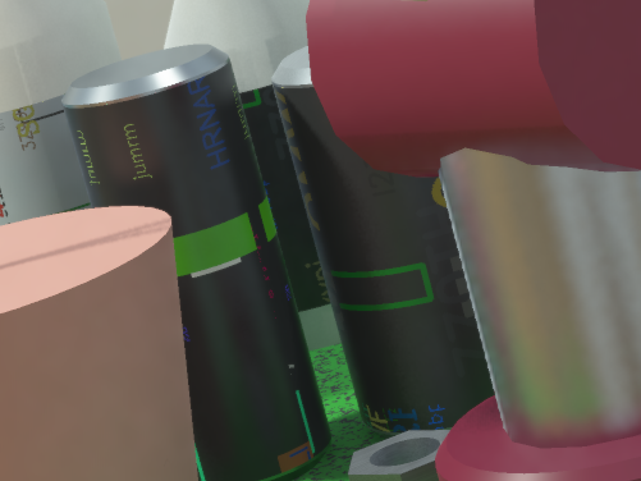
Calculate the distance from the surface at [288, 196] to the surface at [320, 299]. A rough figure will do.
4 centimeters
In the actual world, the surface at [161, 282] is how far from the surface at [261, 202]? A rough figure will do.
10 centimeters
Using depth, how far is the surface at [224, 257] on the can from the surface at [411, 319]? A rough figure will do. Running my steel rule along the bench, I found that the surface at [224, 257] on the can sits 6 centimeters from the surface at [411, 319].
6 centimeters
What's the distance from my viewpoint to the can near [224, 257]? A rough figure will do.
78 centimeters
